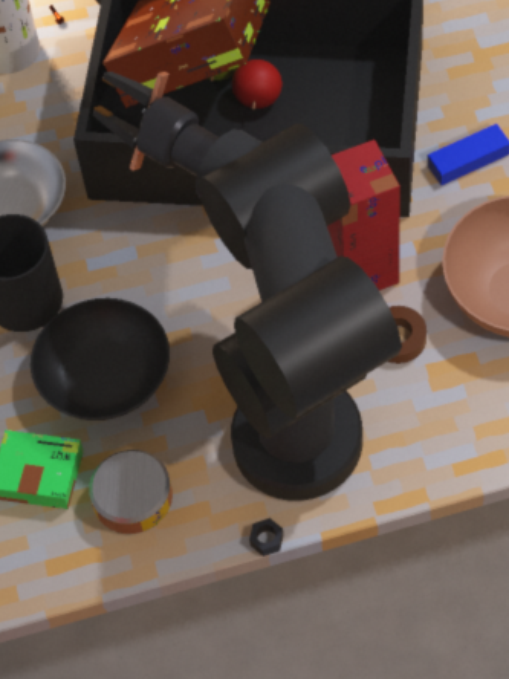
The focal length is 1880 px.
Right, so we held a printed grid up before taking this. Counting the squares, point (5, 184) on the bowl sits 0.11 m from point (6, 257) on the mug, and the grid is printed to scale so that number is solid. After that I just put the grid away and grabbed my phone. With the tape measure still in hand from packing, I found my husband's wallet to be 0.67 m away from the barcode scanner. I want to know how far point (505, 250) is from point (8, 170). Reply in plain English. The direct distance between point (505, 250) and point (8, 170) works out to 0.52 m.
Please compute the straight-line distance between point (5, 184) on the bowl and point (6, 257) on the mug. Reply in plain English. The distance from point (5, 184) on the bowl to point (6, 257) on the mug is 0.11 m.
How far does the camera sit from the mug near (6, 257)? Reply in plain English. The range from the camera to the mug near (6, 257) is 1.87 m.
